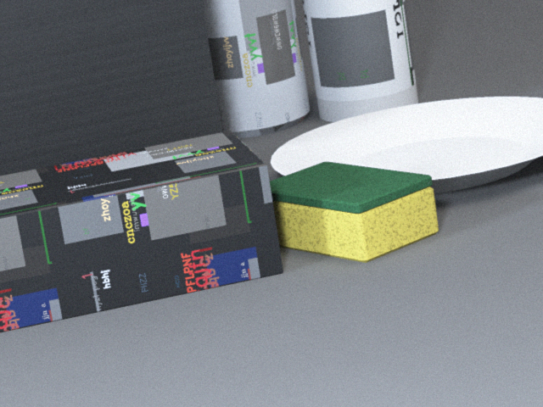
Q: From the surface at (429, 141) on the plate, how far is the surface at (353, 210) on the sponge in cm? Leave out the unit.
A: 23.6
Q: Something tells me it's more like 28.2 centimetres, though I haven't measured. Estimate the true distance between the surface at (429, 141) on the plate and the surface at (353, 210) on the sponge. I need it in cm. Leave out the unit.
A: 23.6
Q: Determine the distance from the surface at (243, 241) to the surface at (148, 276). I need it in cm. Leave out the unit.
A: 5.3
